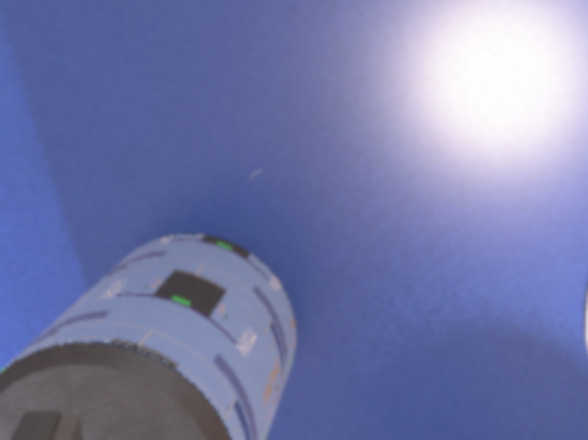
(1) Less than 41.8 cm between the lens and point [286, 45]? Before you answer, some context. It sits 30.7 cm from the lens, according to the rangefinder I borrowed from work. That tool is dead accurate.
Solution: Yes.
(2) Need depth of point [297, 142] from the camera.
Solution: Approximately 31.5 cm.
